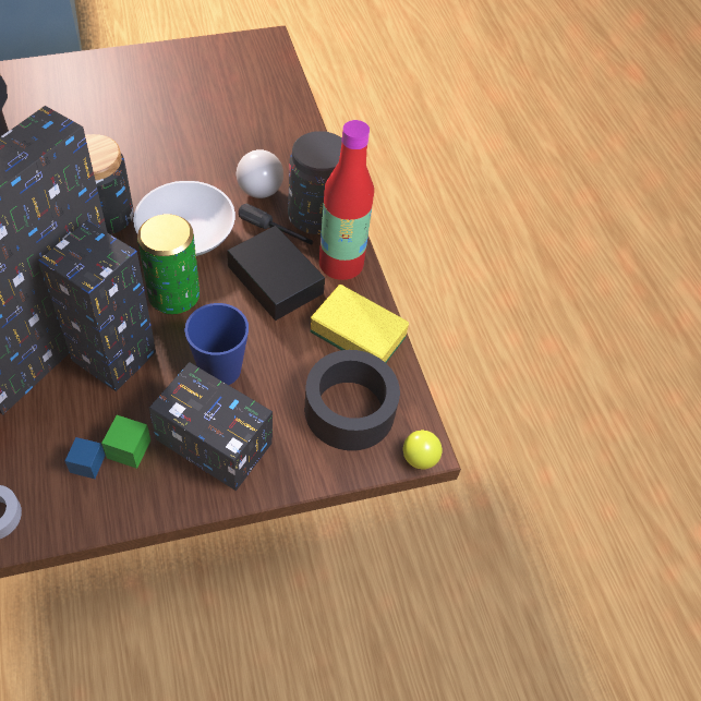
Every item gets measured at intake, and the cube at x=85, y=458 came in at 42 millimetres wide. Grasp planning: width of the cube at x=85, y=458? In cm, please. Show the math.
True size ≈ 4.2 cm, as given
Answer: 4.2 cm
